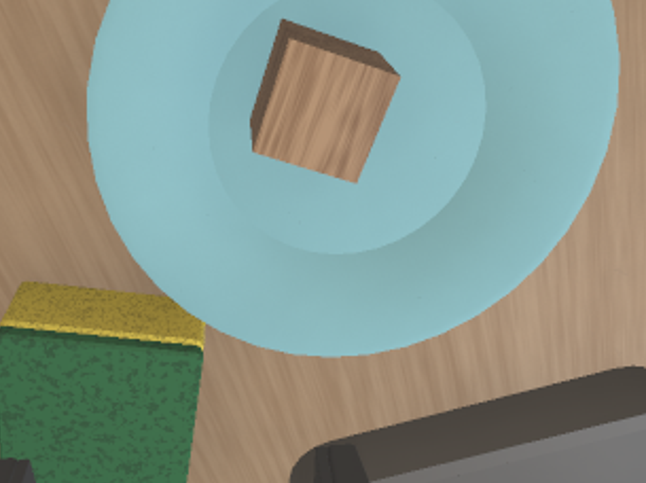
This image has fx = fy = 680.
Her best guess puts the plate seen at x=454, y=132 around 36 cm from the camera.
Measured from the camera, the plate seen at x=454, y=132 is 21 cm away.
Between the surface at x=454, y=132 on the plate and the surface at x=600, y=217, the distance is 6 cm.
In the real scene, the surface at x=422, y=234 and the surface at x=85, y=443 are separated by 13 cm, point to point.
